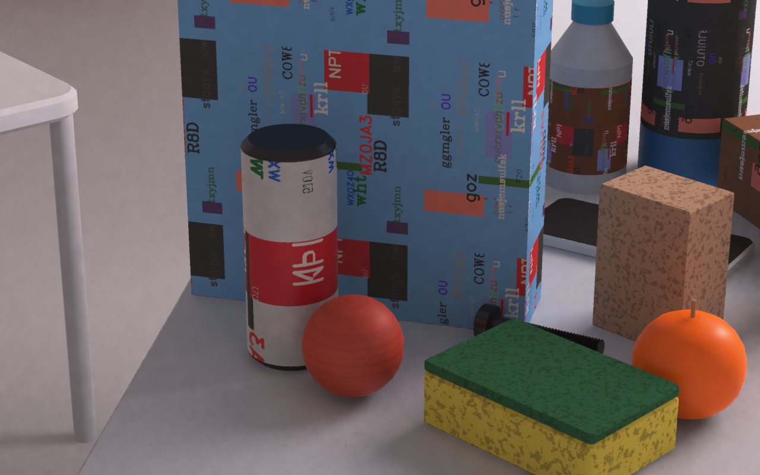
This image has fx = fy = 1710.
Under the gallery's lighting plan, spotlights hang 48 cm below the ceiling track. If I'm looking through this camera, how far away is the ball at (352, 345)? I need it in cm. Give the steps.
Physical span ~ 5.5 cm
Edges: (301, 345), (403, 345)
Apparent span = 403 - 301 = 102 px
Depth = focal length * physical span / apparent span = 1710 * 5.5 / 102 = 92.2 cm
